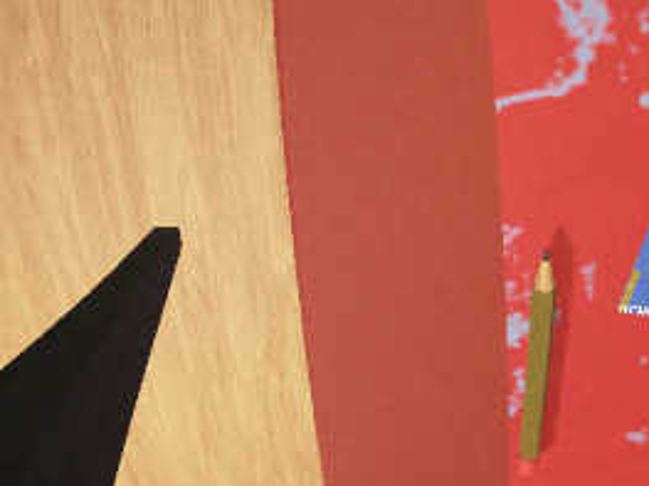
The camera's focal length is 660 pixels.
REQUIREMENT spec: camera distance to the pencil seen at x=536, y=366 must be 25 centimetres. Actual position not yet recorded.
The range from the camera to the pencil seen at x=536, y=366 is 26 centimetres.
